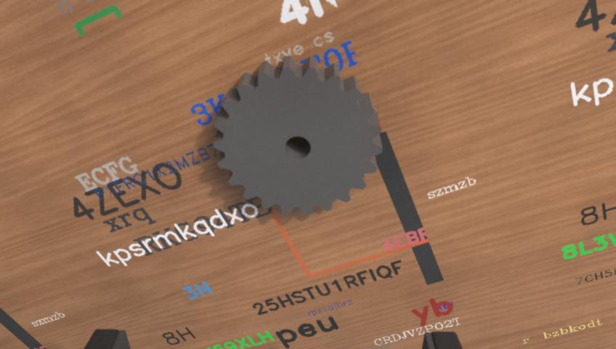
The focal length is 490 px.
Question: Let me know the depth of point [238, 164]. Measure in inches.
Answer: 6 inches

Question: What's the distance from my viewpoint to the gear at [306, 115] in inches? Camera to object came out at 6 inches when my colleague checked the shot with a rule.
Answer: 6 inches

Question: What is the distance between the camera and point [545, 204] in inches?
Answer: 7 inches

